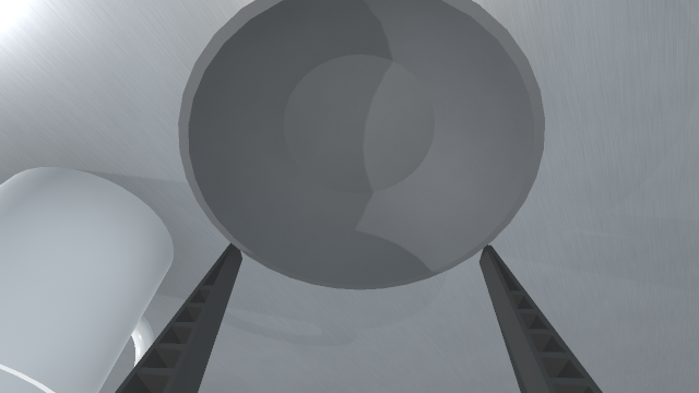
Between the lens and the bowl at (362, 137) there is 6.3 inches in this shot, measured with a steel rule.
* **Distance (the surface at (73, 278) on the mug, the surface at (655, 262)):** 12.2 inches
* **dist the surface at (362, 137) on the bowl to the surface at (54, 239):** 5.5 inches
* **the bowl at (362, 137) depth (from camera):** 6.3 inches
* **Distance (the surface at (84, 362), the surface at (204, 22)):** 5.7 inches
